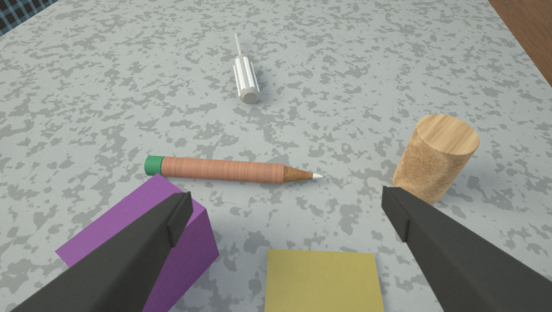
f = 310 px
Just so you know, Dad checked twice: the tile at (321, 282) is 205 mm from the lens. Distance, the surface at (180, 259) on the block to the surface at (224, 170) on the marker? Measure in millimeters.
Approx. 90 mm
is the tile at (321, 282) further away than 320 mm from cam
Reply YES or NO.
NO
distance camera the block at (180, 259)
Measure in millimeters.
Approx. 178 mm
